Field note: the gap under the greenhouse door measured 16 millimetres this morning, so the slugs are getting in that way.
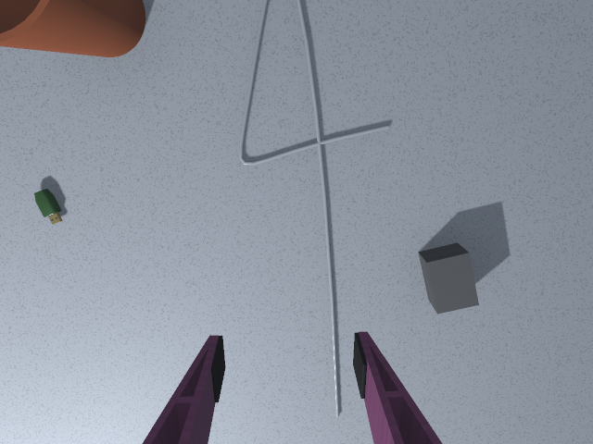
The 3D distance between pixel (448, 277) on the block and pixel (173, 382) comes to 235 millimetres.
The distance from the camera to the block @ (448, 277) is 270 millimetres.
